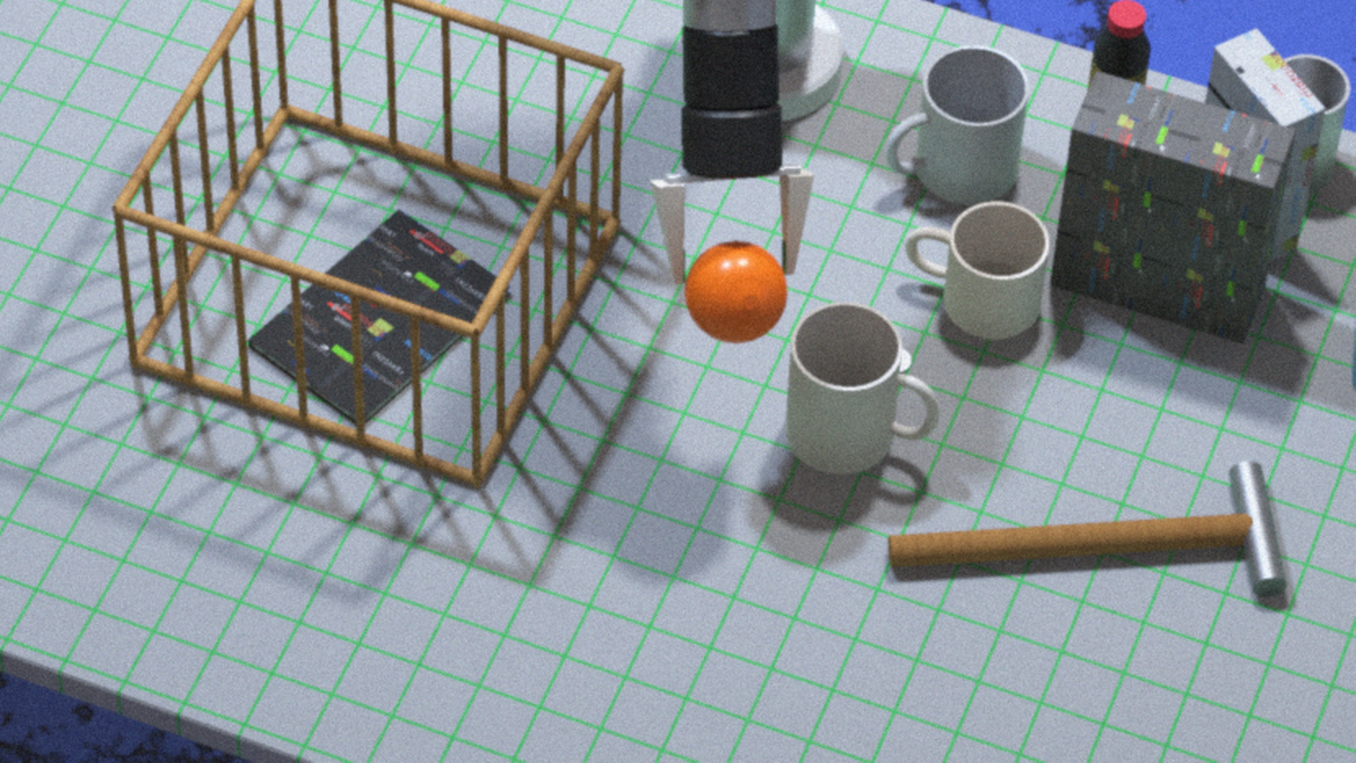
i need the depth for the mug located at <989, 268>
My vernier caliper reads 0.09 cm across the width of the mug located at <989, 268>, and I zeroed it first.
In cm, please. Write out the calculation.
0.09 cm can't be right, so I'll go by the picture.
Actual size ≈ 9.1 cm
Endpoints: (945, 290), (1047, 249)
Apparent size = √((1047 − 945)² + (290 − 249)²) = 110 px
Focal length ≈ 4650 px
Distance from the camera = focal length × actual size / apparent size = 4650 × 9.1 / 110 = 384.7 cm
